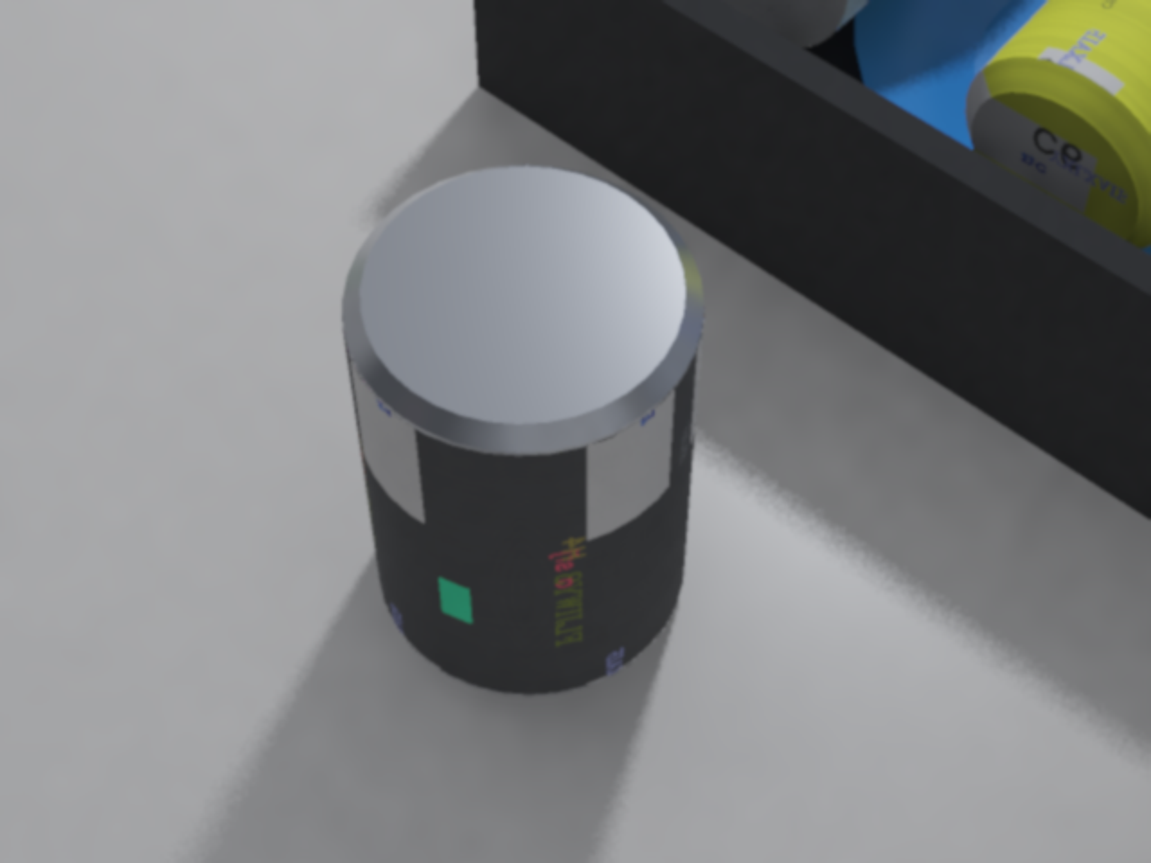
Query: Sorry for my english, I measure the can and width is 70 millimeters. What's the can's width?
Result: 70 millimeters
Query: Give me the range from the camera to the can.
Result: 428 millimeters
